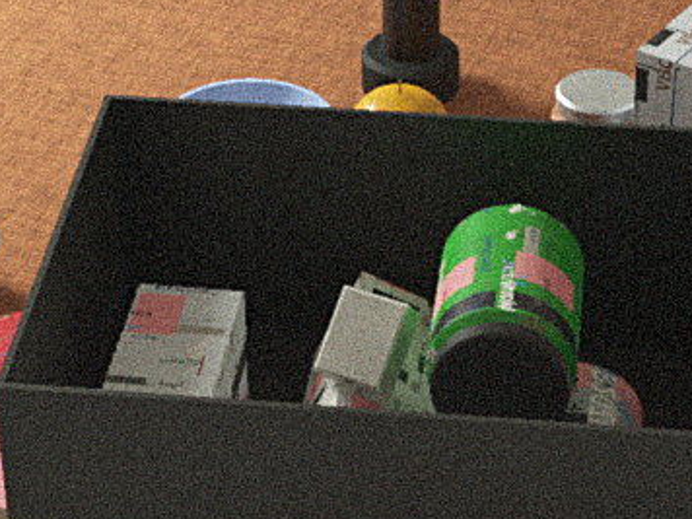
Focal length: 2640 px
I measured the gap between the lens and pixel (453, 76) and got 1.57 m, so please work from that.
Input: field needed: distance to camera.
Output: 1.57 m
